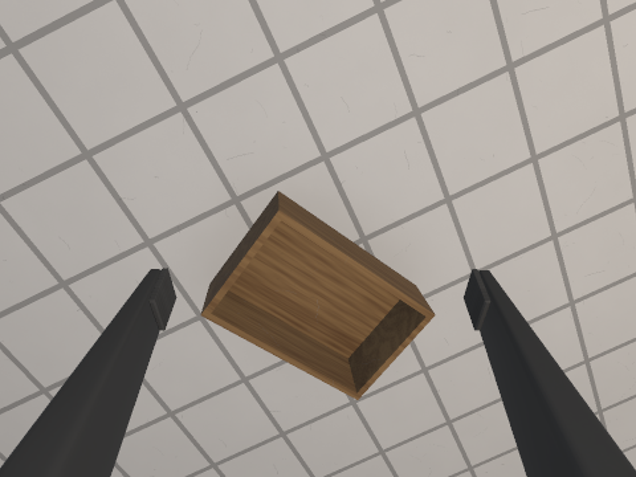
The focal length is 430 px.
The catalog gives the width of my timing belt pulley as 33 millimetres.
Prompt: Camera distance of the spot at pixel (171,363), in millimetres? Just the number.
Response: 291

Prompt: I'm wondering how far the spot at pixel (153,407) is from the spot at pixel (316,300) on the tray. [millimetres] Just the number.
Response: 138

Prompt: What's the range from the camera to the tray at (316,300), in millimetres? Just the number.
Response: 280

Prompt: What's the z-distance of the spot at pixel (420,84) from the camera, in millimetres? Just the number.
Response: 239

